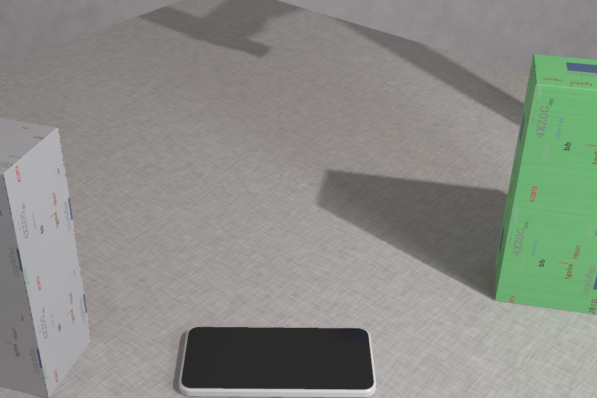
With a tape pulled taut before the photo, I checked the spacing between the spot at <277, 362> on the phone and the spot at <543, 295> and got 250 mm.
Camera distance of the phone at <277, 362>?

Around 680 mm.

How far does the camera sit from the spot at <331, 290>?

Around 772 mm.

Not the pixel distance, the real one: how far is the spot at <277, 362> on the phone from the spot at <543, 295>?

250 mm.

